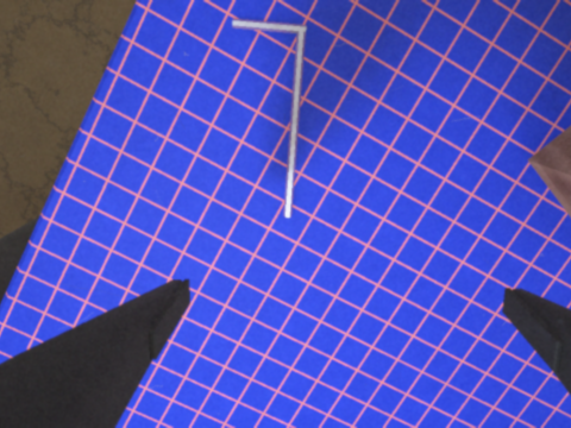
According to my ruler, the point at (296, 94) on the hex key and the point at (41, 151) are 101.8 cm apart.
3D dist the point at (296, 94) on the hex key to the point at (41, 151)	101.8 cm
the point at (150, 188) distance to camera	21.8 cm
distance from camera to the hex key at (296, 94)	20.4 cm
